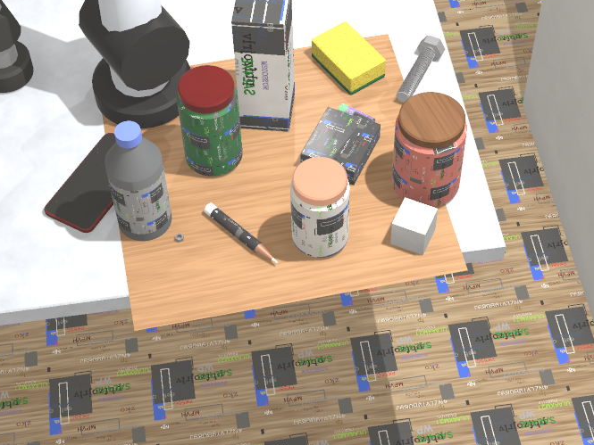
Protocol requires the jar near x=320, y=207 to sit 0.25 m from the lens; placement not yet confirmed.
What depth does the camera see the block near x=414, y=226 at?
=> Roughly 1.52 m
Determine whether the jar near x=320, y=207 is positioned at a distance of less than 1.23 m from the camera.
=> No
